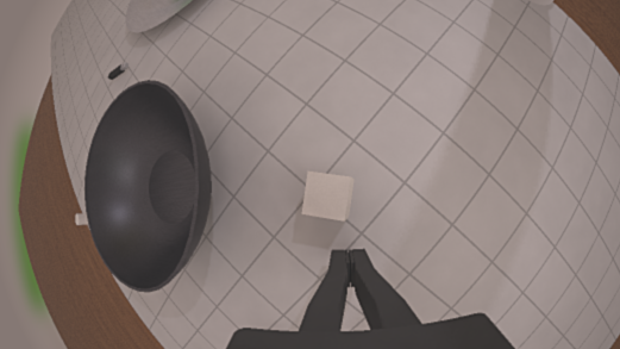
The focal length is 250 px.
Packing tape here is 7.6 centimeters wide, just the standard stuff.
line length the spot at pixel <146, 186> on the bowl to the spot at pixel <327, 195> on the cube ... 20.7 centimeters
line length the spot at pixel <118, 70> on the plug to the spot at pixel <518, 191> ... 49.2 centimeters
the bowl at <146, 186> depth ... 23.7 centimeters
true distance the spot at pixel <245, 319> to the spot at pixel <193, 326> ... 7.6 centimeters
